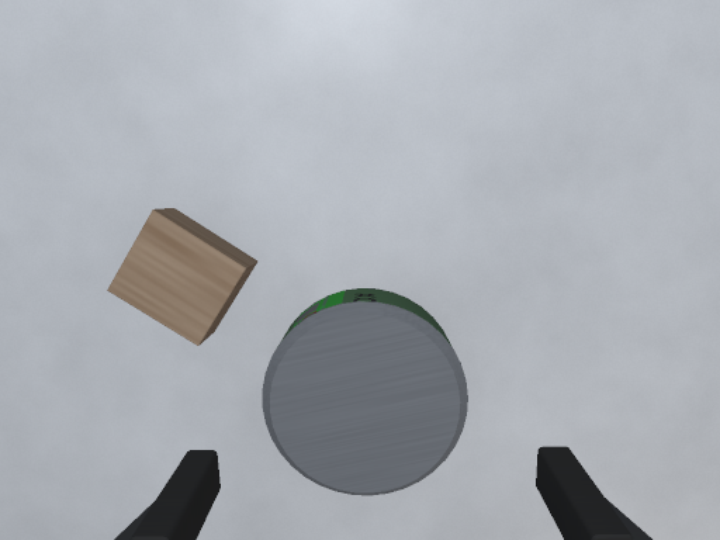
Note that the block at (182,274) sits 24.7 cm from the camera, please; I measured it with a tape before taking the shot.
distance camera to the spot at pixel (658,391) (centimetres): 28.1
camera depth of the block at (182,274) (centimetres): 24.7
